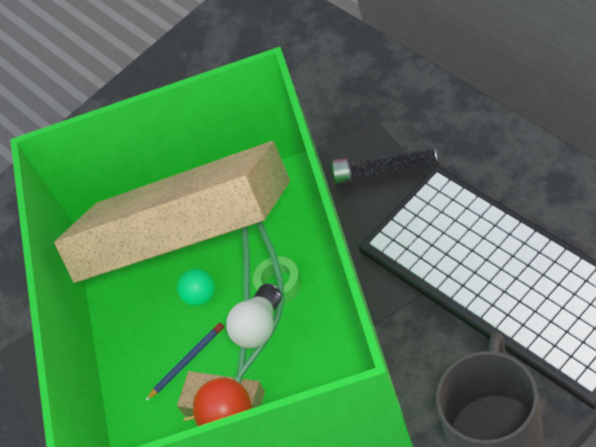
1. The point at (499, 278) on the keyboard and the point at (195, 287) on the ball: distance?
316 millimetres.
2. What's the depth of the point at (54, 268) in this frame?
1221 millimetres.
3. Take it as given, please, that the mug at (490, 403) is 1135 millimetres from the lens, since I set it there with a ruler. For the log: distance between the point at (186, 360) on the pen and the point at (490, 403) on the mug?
318 millimetres.
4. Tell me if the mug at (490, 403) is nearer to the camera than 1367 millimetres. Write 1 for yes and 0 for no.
1
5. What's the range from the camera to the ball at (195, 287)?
1245 millimetres.
